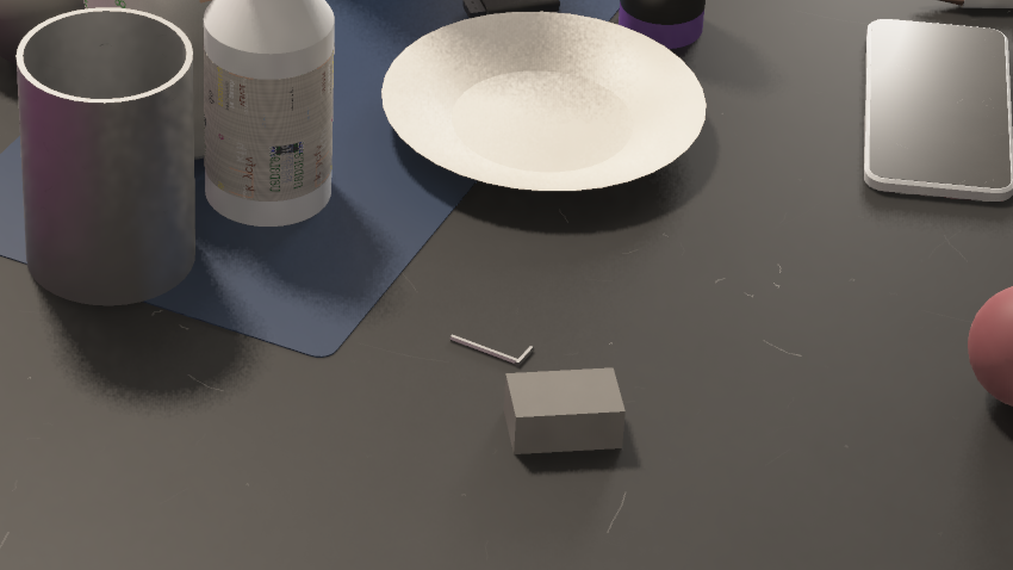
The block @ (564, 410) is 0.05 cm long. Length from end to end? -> About 0.05 m, going by the photo. Is 0.05 cm a typo?
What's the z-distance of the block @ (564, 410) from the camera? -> 1.45 m
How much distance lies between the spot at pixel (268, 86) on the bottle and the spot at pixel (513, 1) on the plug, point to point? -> 0.24 m
